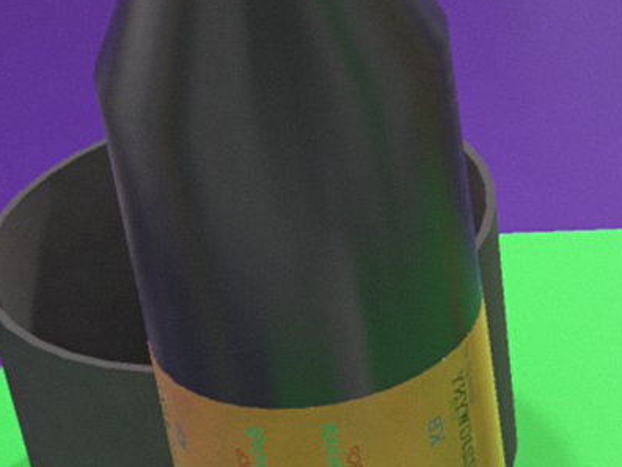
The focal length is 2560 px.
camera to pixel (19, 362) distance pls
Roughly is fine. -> Approximately 80 centimeters
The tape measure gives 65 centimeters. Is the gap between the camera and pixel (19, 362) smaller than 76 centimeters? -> Yes
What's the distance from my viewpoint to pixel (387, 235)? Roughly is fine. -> Approximately 50 centimeters
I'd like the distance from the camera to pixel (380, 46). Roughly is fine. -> Approximately 48 centimeters
